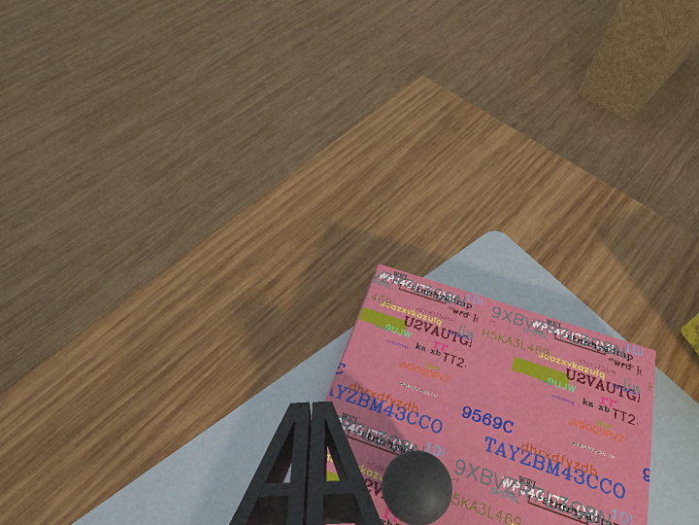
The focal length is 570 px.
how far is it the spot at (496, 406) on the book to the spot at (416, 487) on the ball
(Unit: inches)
2.7 in

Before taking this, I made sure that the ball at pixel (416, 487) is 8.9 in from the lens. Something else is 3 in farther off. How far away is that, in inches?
11.9 in

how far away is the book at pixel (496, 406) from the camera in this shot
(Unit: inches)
10.9 in

